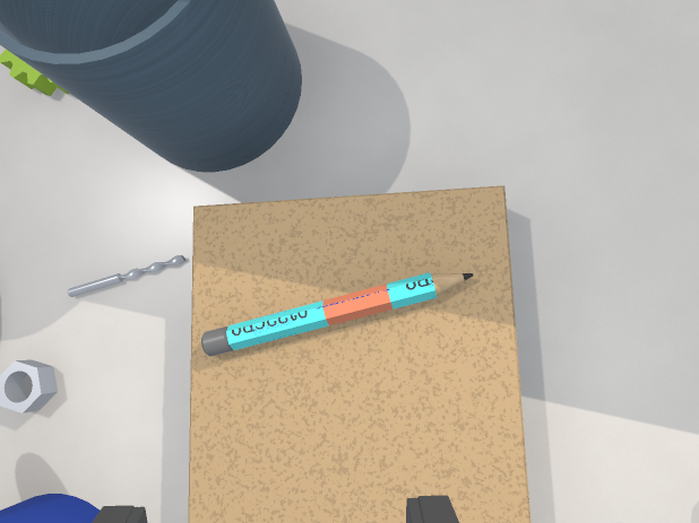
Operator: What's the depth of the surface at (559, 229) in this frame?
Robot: approximately 20.6 cm
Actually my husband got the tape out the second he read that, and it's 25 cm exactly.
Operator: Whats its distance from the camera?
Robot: 25 cm
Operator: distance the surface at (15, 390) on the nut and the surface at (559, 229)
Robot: approximately 28.8 cm
